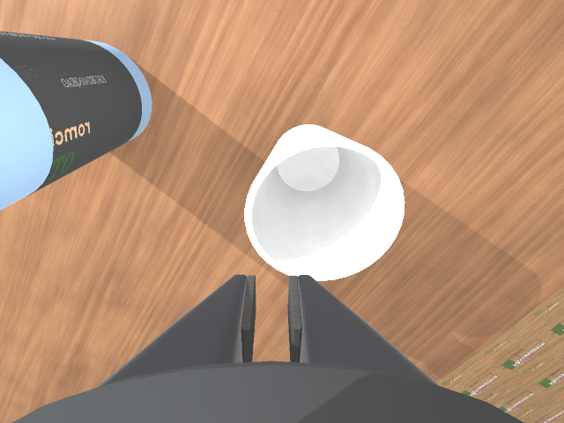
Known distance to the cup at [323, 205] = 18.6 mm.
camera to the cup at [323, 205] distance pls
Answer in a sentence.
That 18.6 mm doesn't fit this picture. I'd estimate 18.6 cm.
